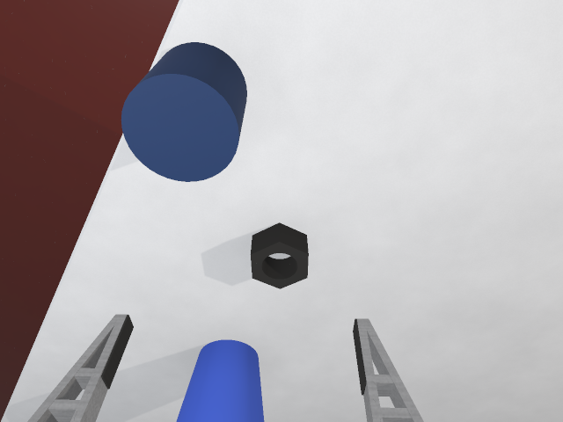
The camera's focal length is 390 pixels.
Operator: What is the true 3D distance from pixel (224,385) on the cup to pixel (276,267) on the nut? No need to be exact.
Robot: 11 cm
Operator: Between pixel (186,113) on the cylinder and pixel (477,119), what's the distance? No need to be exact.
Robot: 16 cm
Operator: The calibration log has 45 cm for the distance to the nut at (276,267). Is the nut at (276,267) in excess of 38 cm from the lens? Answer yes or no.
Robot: yes
